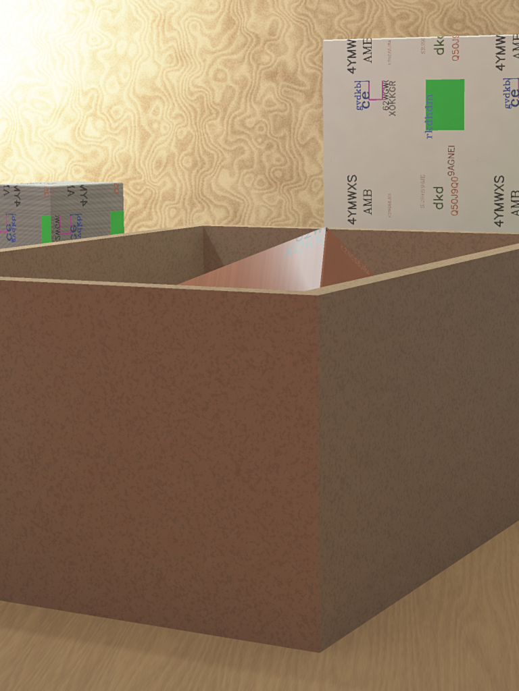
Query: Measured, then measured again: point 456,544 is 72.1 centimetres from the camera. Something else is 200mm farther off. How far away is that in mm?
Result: That would be 921mm.
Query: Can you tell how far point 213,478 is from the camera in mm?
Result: It's 615mm away.
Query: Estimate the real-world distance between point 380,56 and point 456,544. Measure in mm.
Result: 354mm
